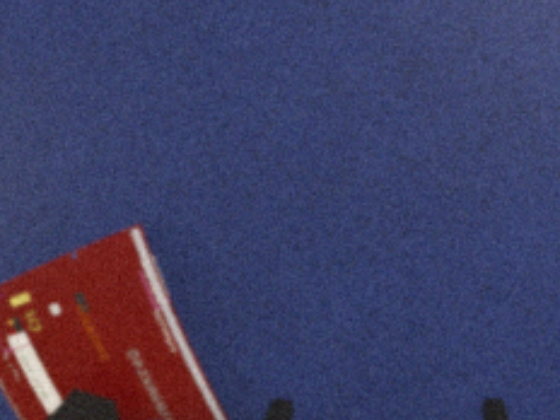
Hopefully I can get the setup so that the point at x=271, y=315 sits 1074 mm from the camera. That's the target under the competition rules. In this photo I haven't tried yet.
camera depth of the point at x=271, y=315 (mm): 211
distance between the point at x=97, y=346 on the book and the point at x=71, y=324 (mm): 21
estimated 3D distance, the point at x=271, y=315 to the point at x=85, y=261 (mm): 105
